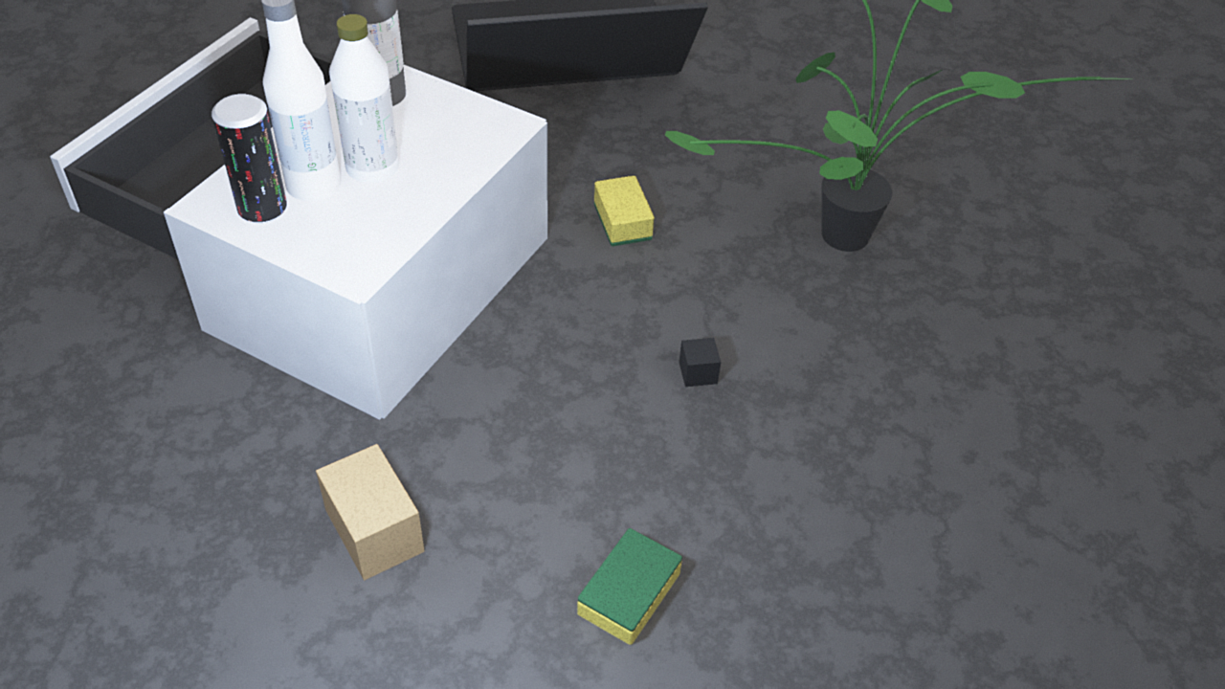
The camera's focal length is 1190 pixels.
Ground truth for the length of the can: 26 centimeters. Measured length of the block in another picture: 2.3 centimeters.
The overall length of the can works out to 26 centimeters.
